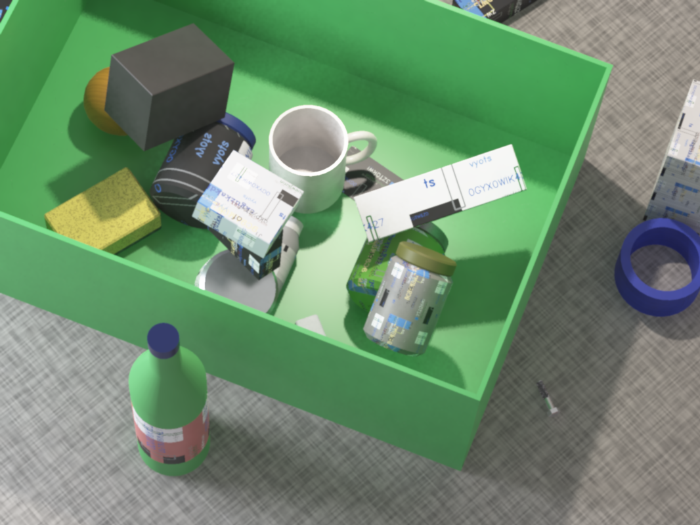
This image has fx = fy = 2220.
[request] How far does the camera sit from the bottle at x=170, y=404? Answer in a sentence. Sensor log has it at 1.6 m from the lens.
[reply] That's 1.6 m.
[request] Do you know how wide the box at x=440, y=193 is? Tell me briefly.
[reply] 0.04 m wide.
